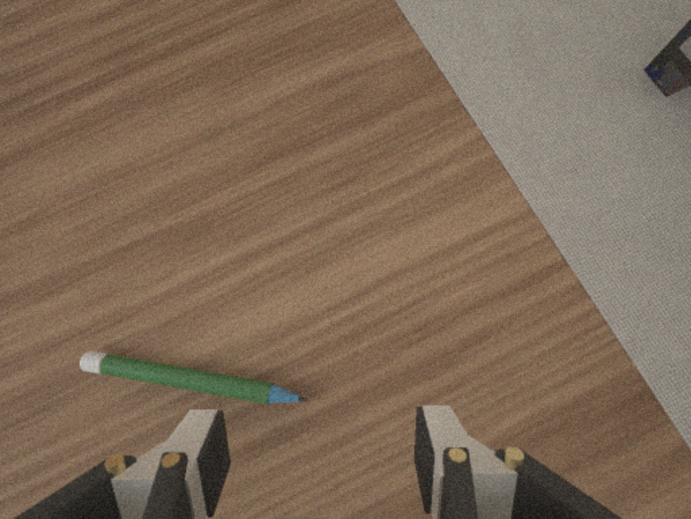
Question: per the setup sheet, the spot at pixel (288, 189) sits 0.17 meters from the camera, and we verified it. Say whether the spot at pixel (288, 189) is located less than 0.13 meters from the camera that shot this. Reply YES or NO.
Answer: NO

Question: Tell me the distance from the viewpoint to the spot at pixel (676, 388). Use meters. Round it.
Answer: 0.73 meters

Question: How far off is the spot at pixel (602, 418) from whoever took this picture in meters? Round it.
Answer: 0.14 meters

